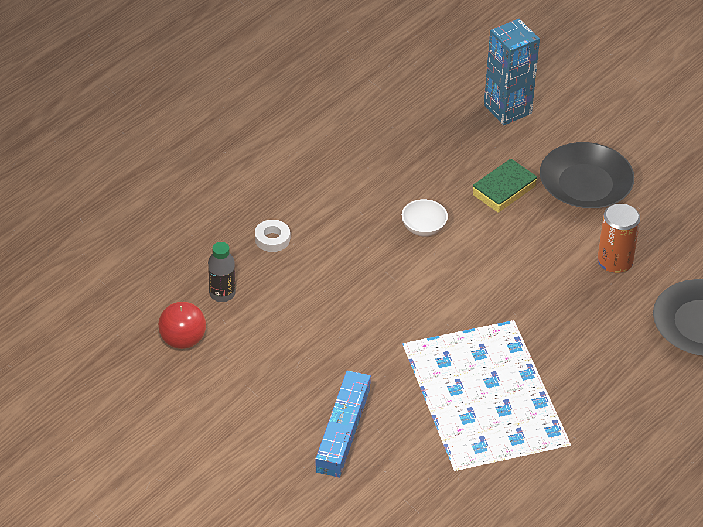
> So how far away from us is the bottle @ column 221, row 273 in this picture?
3.97 m.
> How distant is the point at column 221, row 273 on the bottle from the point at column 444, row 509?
0.61 m.
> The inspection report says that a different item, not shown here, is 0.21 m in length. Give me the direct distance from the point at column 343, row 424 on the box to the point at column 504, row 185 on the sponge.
0.67 m.
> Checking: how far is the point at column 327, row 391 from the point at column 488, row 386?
0.28 m.
